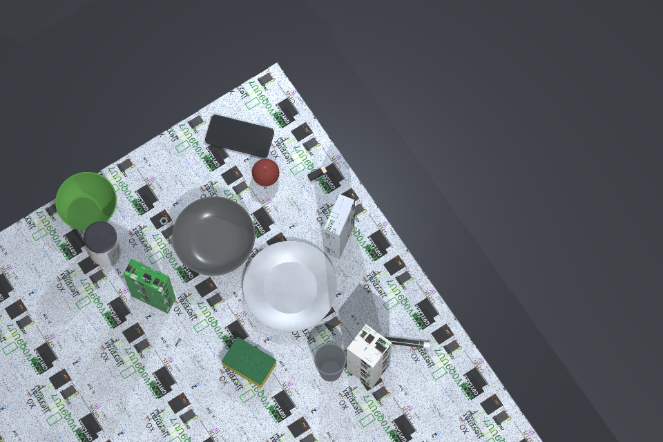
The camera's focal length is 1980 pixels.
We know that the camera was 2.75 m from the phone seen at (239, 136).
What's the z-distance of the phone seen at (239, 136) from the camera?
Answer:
2.75 m
